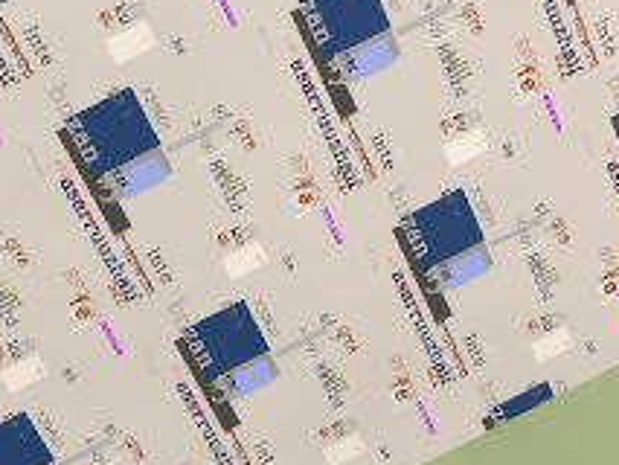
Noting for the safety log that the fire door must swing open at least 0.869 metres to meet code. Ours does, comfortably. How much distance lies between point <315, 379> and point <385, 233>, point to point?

0.047 metres.

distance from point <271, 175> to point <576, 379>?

0.115 metres.

